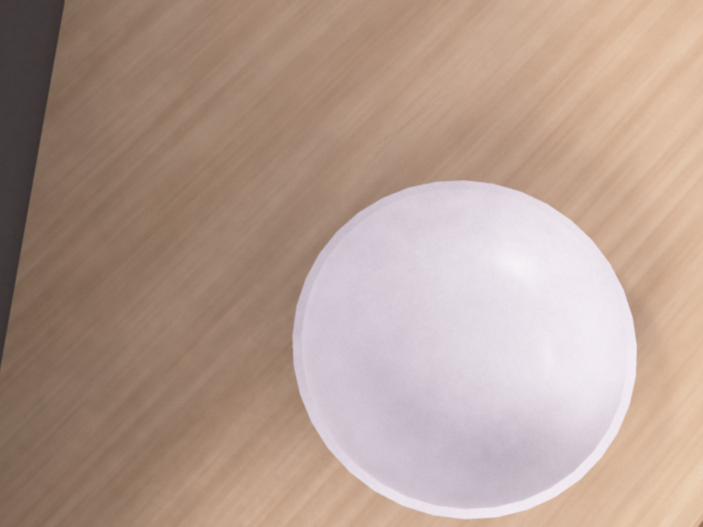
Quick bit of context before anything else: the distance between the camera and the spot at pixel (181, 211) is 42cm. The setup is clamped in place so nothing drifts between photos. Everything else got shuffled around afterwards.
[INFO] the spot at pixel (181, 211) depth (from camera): 42cm
